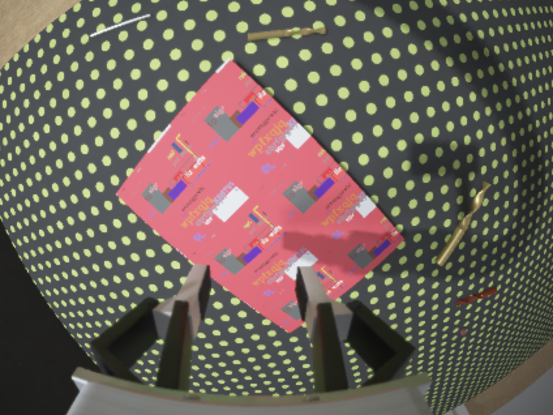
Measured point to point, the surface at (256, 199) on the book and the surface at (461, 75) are 238 millimetres apart.
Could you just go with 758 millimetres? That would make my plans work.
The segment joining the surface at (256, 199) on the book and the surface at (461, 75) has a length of 238 millimetres.
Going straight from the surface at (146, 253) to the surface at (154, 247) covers 13 millimetres.
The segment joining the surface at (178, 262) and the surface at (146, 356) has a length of 184 millimetres.
